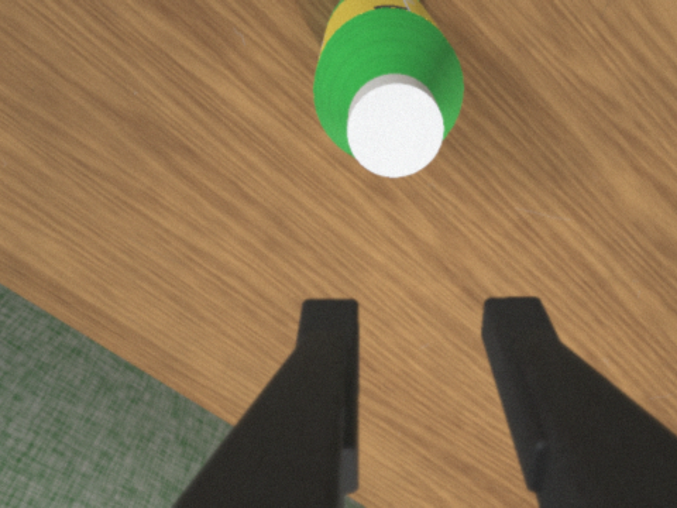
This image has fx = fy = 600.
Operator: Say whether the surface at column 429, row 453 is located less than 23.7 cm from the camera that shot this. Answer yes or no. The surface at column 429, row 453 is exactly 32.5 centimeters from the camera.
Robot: No.
